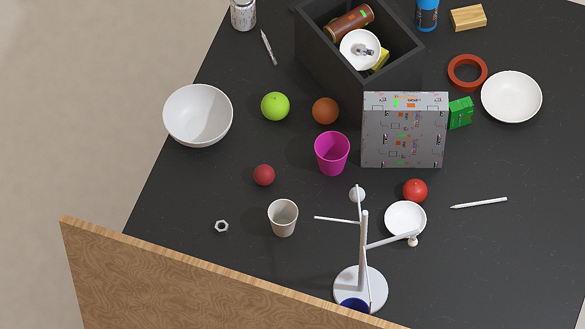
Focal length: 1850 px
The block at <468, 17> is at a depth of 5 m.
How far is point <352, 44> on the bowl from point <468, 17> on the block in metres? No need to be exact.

about 0.4 m

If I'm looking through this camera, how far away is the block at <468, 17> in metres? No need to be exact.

5 m

